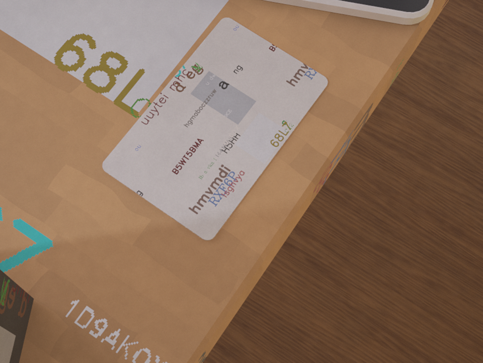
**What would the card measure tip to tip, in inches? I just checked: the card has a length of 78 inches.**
78 inches can't be right. It looks like about 3.4 inches.

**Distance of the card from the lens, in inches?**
about 12.2 inches

